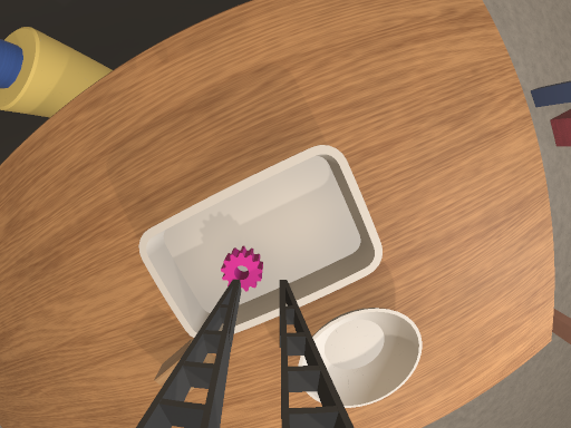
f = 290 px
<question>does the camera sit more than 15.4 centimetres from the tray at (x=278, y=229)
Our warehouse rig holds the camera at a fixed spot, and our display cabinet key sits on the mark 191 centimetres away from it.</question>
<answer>Yes</answer>
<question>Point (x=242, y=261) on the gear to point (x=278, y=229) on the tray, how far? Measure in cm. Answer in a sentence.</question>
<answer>In the real scene, point (x=242, y=261) on the gear and point (x=278, y=229) on the tray are separated by 3.8 centimetres, point to point.</answer>
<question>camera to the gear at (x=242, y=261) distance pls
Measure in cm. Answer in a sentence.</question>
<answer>Seen from the camera, the gear at (x=242, y=261) lies at a depth of 21.1 centimetres.</answer>
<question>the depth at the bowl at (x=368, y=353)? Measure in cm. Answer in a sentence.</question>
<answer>Along the camera's viewing axis, the bowl at (x=368, y=353) is 25 centimetres out.</answer>
